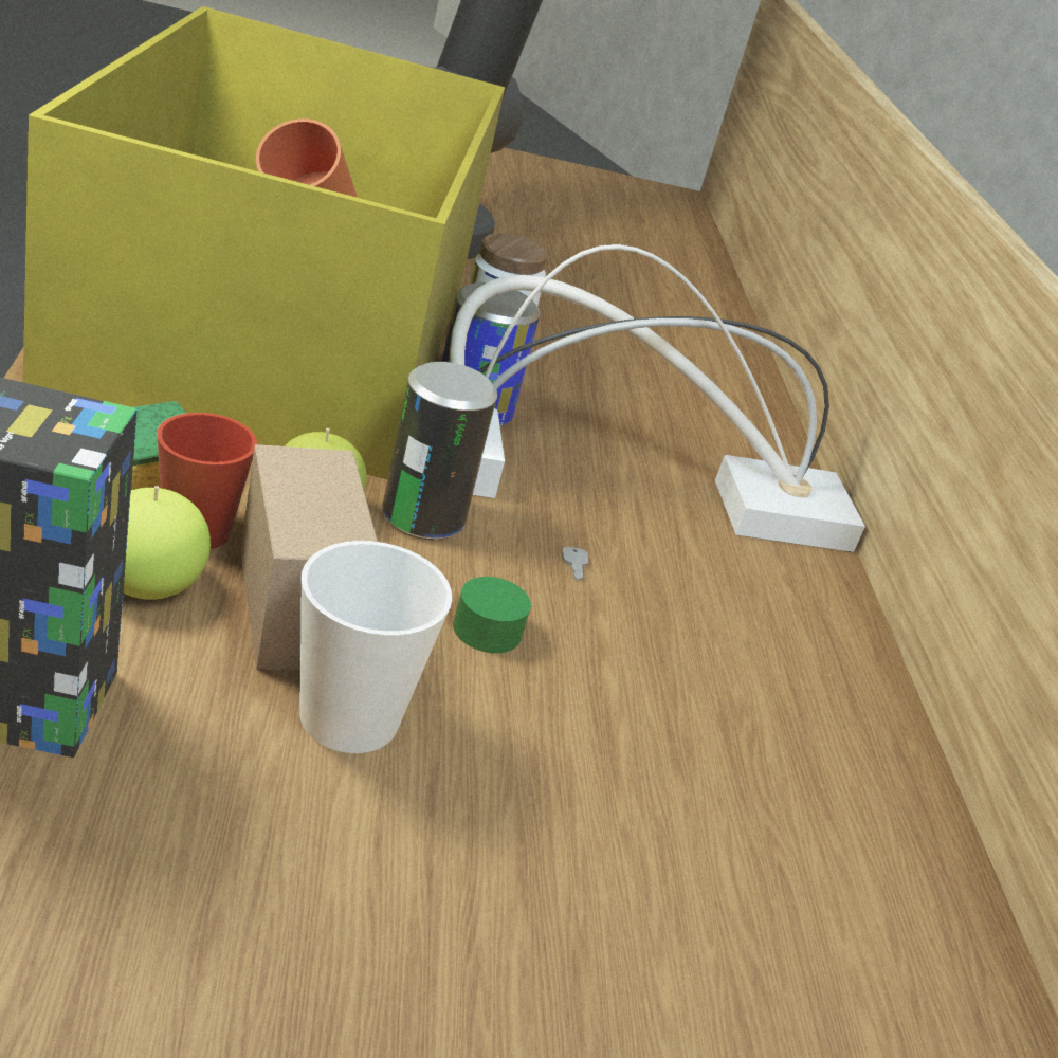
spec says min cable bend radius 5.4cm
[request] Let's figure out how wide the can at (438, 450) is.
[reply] Approximately 6.4cm.
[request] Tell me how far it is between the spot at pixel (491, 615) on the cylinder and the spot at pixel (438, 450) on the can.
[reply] ~13.5cm
